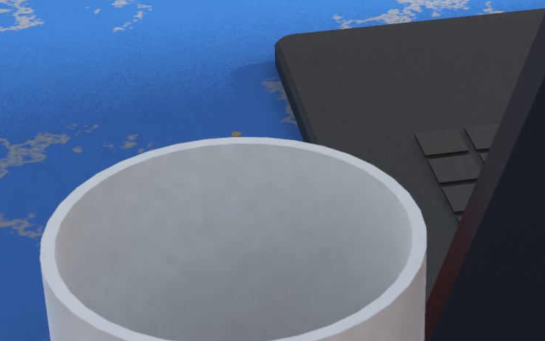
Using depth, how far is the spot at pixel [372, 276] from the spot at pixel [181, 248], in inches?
approx. 1.9 inches
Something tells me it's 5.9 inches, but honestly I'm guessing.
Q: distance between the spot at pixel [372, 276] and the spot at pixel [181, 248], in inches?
approx. 1.9 inches
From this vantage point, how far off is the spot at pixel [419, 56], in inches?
approx. 24.1 inches
